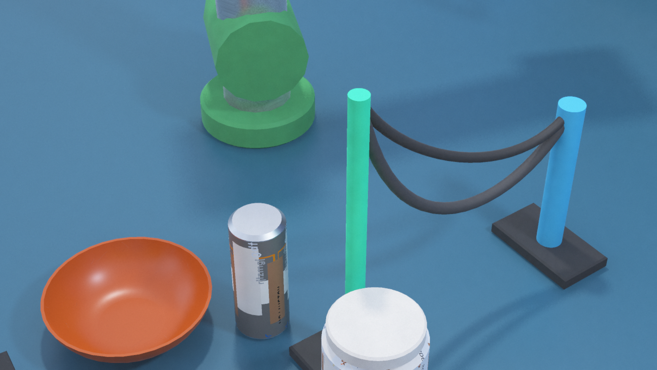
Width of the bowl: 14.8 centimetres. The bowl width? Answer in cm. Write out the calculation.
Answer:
True size = 14.8 cm (your figure)
So the width is 14.8 cm.
